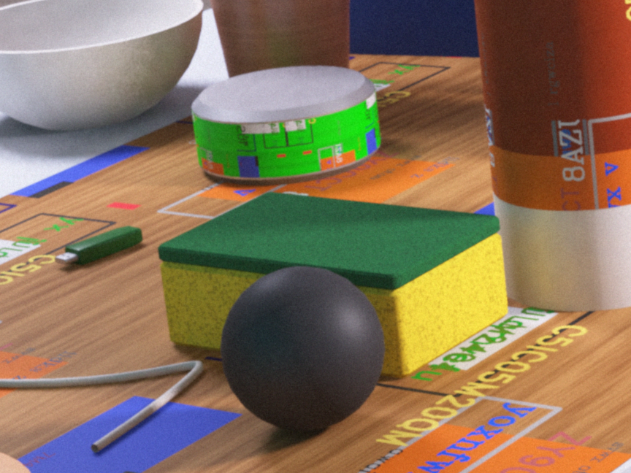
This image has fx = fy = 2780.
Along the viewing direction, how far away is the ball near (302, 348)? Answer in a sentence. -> Along the camera's viewing axis, the ball near (302, 348) is 36.7 inches out.
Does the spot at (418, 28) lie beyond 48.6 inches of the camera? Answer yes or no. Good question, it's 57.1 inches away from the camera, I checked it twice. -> Yes.
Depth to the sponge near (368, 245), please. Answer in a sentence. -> The camera sees the sponge near (368, 245) at a depth of 40.4 inches.
